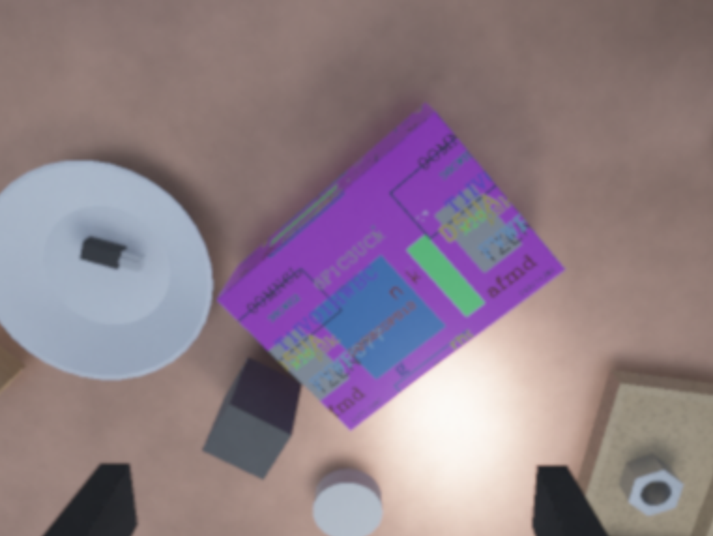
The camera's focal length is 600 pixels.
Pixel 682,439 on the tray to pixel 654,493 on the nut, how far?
0.051m
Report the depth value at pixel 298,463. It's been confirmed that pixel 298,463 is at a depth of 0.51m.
0.51m
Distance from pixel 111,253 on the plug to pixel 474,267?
0.255m
